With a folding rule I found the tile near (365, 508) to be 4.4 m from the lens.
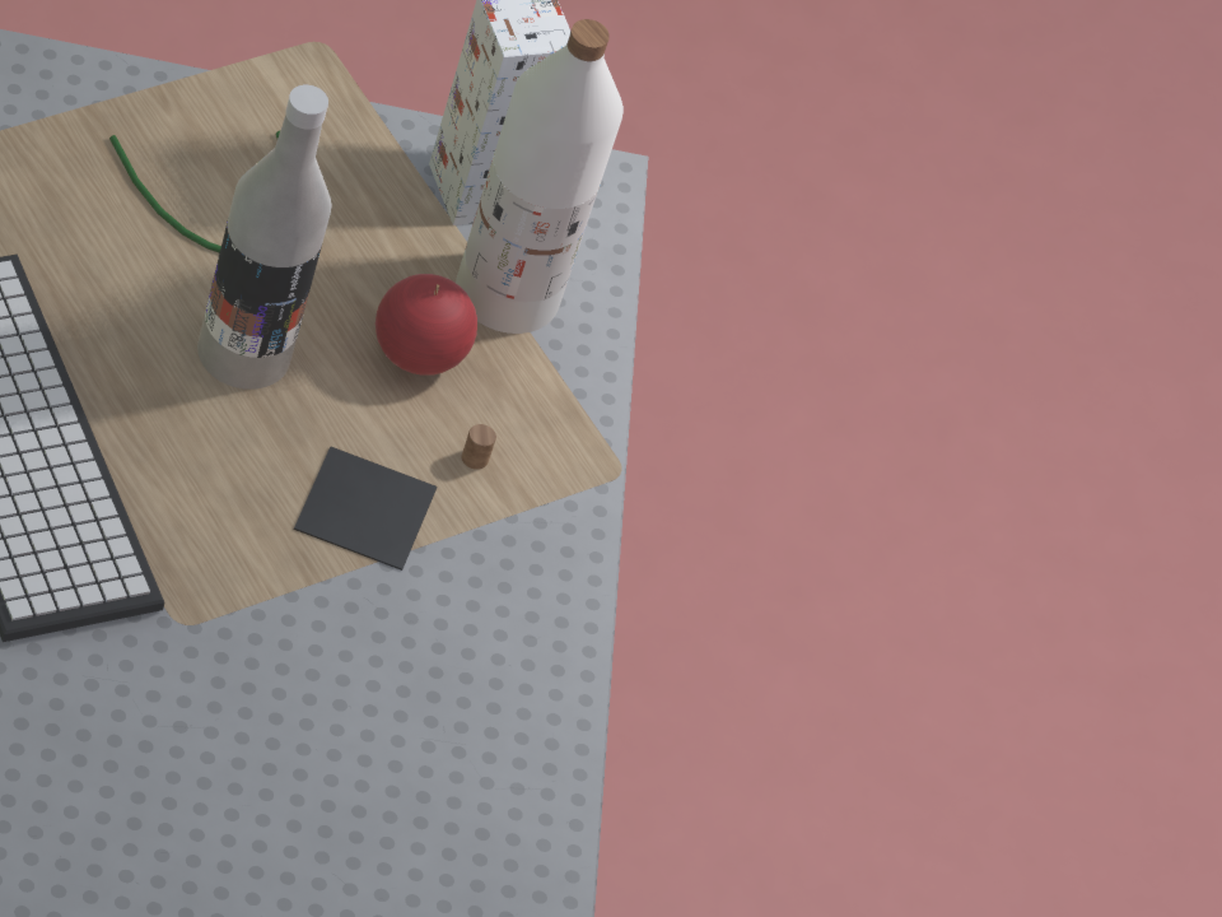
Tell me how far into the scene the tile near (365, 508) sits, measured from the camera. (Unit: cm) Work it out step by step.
Distance ≈ 440.0 cm (your figure)
No estimate is needed, so the answer is 440.0 cm.
